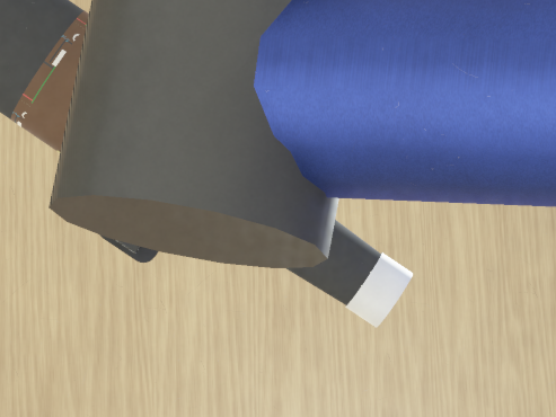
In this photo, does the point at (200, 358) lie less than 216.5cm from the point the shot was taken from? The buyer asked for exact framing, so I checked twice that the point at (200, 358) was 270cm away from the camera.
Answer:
No
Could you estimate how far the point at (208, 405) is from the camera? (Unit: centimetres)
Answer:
~269cm
